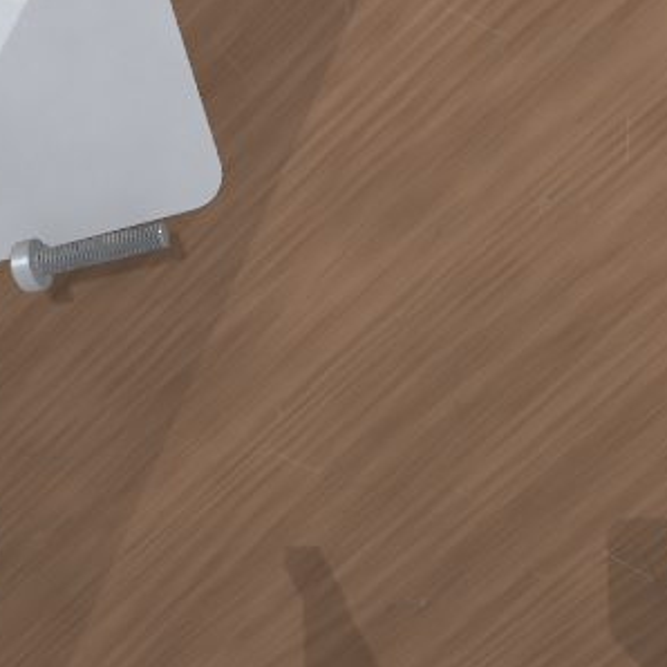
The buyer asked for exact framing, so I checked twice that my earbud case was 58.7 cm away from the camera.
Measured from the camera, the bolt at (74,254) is 22.2 cm away.
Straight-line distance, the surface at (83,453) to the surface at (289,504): 6.9 cm.
